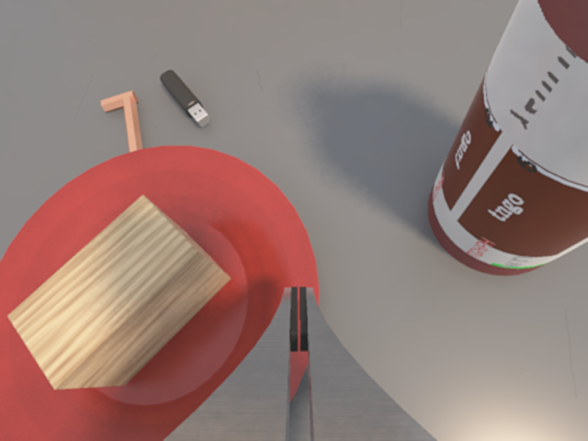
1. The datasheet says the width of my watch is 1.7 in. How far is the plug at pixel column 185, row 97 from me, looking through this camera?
9.5 in.
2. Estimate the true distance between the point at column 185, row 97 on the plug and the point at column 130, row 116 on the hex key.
I get 1.6 in.
